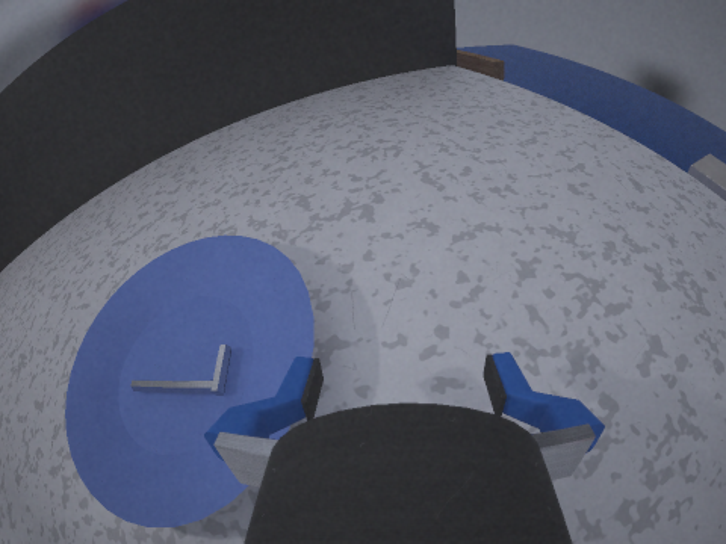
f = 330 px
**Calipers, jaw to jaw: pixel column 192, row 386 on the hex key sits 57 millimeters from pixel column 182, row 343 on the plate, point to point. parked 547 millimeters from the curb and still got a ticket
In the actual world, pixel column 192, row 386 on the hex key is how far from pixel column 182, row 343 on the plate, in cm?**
5.7 cm.

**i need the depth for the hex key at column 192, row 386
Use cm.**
Roughly 21.7 cm.

